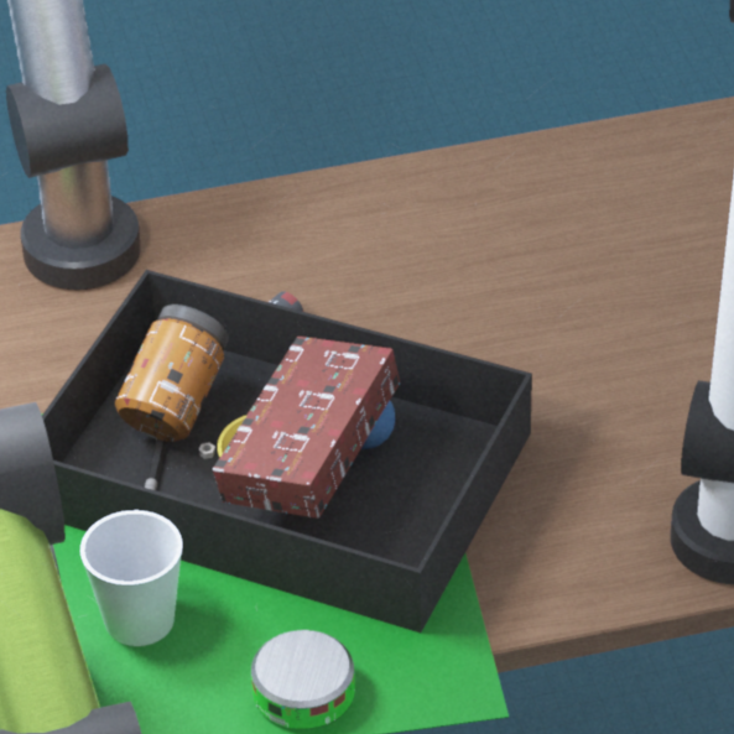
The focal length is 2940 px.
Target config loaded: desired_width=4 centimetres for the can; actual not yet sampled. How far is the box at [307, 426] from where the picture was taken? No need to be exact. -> Around 253 centimetres.
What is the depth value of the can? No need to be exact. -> Somewhere near 241 centimetres.
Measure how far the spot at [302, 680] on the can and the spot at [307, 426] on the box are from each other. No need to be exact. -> Close to 24 centimetres.
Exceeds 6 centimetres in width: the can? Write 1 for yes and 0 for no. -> 1
